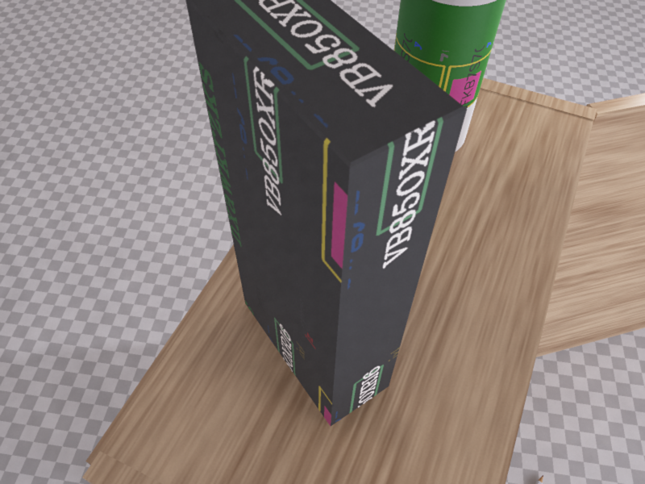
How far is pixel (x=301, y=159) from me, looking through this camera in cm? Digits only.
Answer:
15.2
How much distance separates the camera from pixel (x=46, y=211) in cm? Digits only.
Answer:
100.9
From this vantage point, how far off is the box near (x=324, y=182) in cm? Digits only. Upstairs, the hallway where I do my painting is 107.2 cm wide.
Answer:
14.6
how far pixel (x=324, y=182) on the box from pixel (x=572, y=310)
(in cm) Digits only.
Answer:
68.1
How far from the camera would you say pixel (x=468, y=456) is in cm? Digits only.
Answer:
27.2
